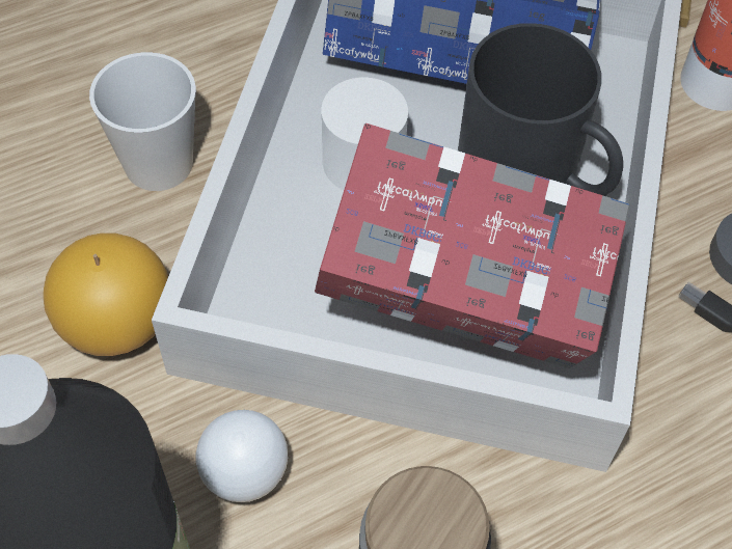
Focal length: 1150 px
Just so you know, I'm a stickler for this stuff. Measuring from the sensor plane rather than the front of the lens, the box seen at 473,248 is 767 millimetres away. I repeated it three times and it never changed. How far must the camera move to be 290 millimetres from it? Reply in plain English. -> That would be 477 millimetres.
